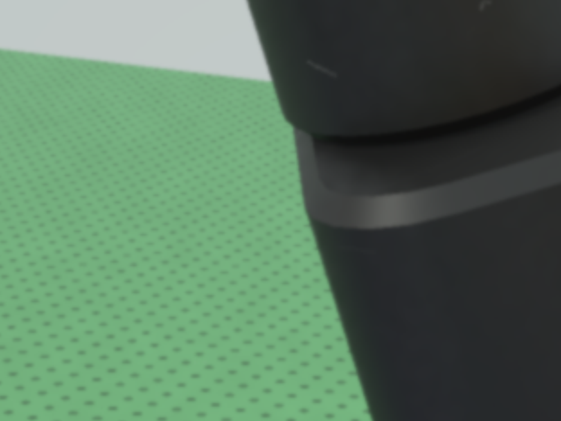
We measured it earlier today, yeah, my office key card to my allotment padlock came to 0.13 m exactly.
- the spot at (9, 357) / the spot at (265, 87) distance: 2.187 m.
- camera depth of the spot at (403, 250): 0.245 m.
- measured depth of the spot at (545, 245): 0.244 m.
